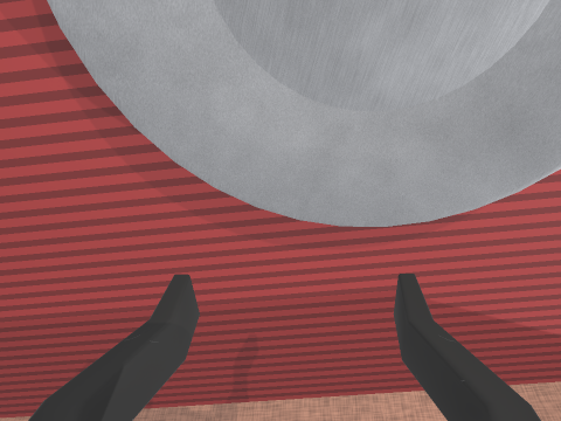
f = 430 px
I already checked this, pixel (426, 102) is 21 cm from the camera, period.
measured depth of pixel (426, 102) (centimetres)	21
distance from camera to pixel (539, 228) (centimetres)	26
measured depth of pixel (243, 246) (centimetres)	28
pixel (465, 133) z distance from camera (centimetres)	21
